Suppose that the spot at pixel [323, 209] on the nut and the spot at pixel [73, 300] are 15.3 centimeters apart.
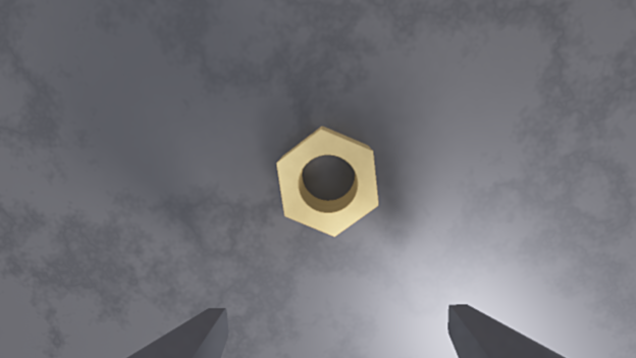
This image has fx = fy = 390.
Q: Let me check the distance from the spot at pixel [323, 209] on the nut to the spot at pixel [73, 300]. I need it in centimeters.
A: 15.3 centimeters
